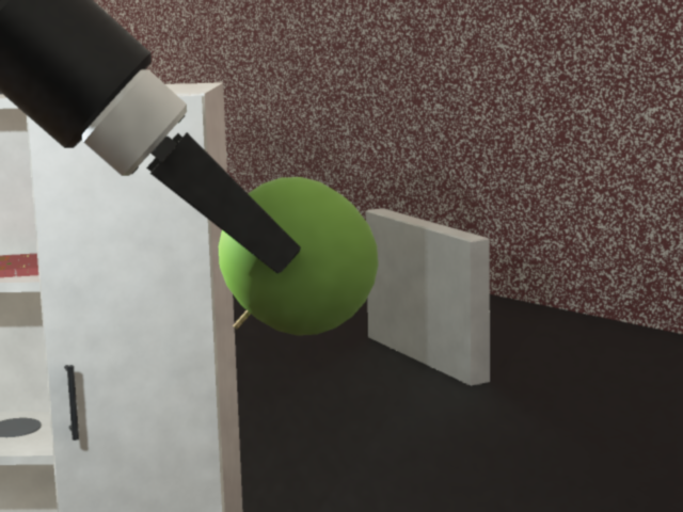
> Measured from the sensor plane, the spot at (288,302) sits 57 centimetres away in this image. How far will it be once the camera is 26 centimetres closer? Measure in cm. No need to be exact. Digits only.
31
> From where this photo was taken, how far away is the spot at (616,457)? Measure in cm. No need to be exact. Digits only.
291
